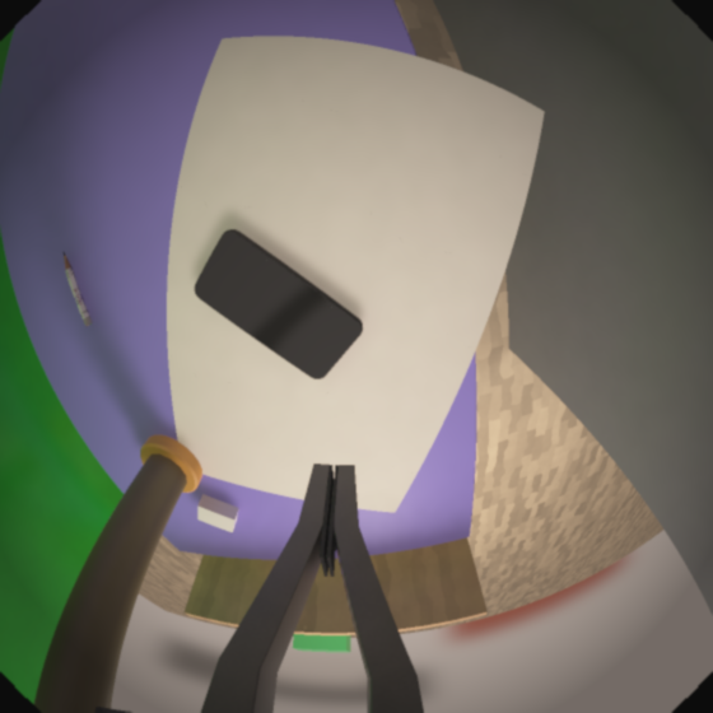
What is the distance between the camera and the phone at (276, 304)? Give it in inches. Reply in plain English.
The depth of the phone at (276, 304) is 9.1 in.
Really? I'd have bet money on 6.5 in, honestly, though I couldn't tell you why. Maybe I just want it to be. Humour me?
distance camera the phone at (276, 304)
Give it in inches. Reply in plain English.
The distance from the camera to the phone at (276, 304) is 9.1 in.
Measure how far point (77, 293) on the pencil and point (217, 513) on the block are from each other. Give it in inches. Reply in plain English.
Measured point to point, point (77, 293) on the pencil and point (217, 513) on the block are 13 in apart.
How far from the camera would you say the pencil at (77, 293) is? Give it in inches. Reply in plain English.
The pencil at (77, 293) sits 8.6 in from the camera.
